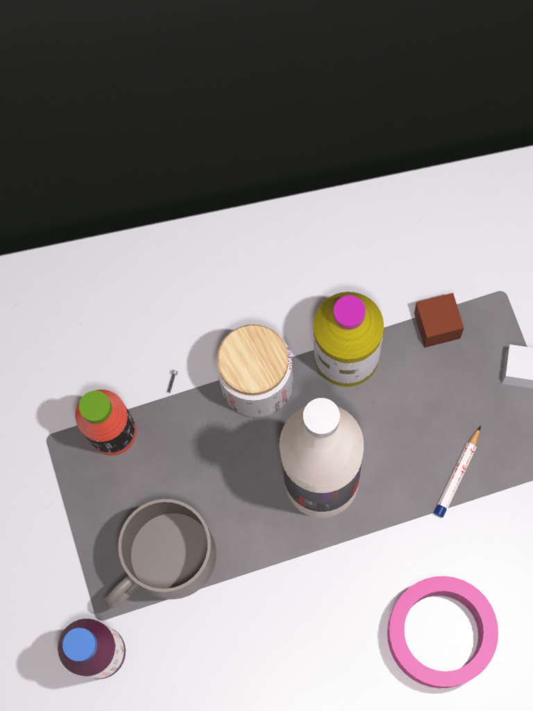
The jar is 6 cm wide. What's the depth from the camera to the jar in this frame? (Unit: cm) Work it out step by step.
True size = 6.0 cm (given)
Edges: (217, 373), (291, 367)
Size in pixels = √((291 - 217)² + (373 - 367)²) = 74 px
Focal length ≈ 1380 px
Depth = focal length · true size / size in pixels = 1380 · 6.0 / 74 = 111.9 cm
